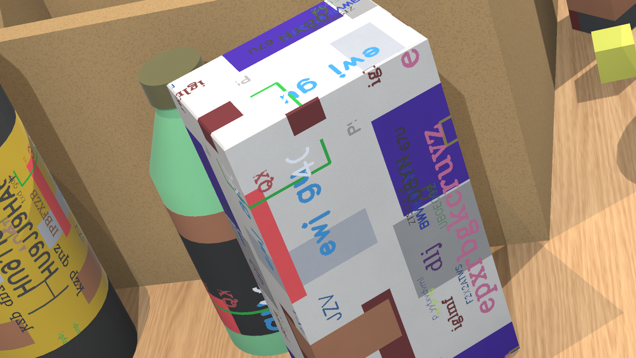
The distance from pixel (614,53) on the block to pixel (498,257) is 156 millimeters.
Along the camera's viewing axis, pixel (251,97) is 473 millimeters out.
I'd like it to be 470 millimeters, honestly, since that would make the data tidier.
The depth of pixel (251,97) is 473 millimeters.
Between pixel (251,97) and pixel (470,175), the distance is 168 millimeters.
